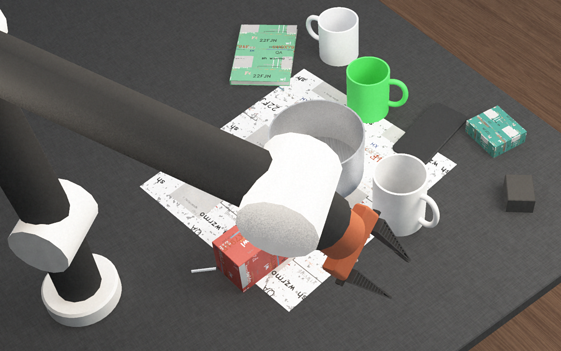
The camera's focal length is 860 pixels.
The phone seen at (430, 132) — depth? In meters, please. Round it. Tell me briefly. In camera coordinates, the phone seen at (430, 132) has a depth of 1.6 meters.
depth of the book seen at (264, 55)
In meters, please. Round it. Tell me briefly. Along the camera's viewing axis, the book seen at (264, 55) is 1.8 meters out.
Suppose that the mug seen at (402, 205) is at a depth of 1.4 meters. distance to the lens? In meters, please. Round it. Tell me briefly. Relative to the camera, the mug seen at (402, 205) sits at a depth of 1.4 meters.
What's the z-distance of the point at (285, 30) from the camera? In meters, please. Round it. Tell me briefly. Seen from the camera, the point at (285, 30) lies at a depth of 1.8 meters.
